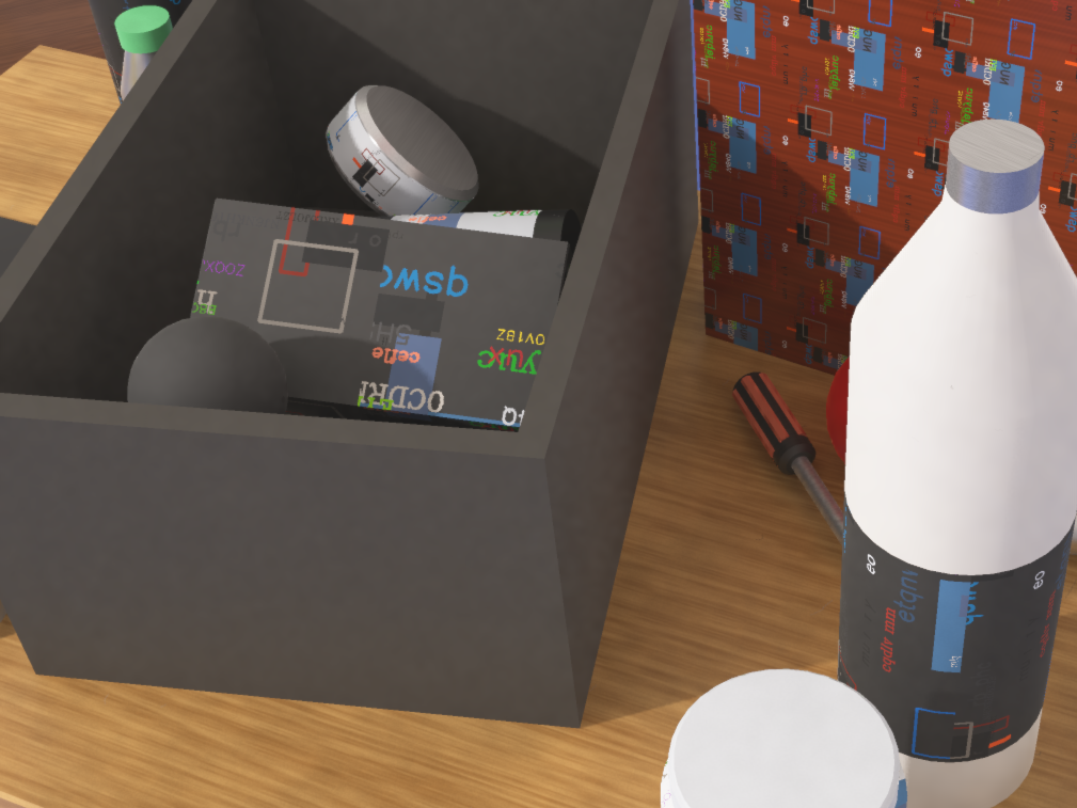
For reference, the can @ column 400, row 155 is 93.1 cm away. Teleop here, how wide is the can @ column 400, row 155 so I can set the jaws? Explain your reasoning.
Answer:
Depth ≈ 93.1 cm (from the question)
Edge pixels: (347, 105), (455, 212)
Size in pixels = √((455 − 347)² + (212 − 105)²) = 152 px
Focal length ≈ 1710 px
Real size = depth × size in pixels ÷ focal length = 93.1 × 152 ÷ 1710 = 8.3 cm
